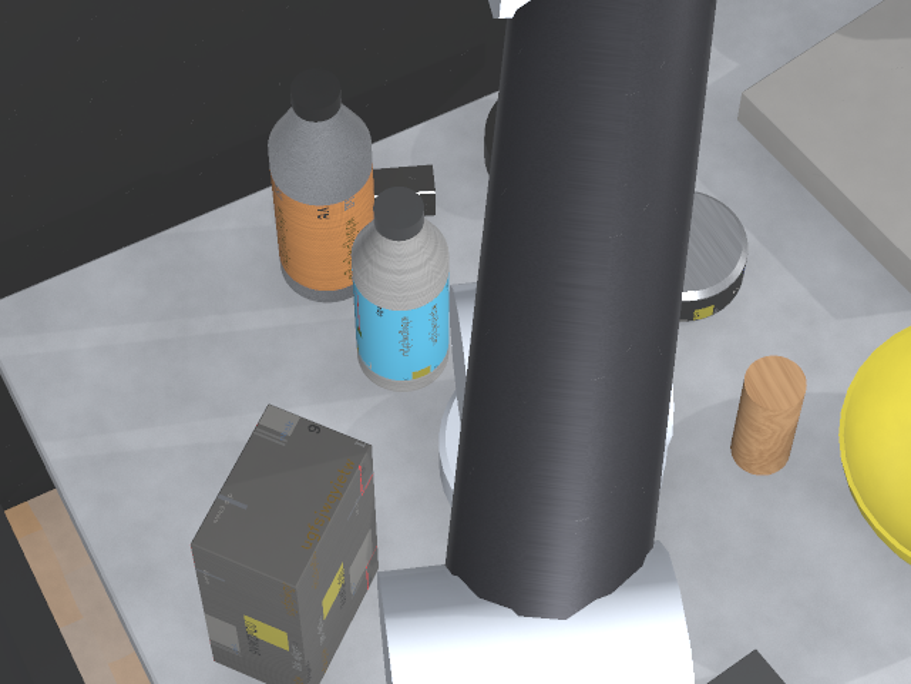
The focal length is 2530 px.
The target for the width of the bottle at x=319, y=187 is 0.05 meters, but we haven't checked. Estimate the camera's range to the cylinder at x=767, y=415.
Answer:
Roughly 1.52 meters.
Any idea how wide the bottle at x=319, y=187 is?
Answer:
I'd put it at 0.06 meters.
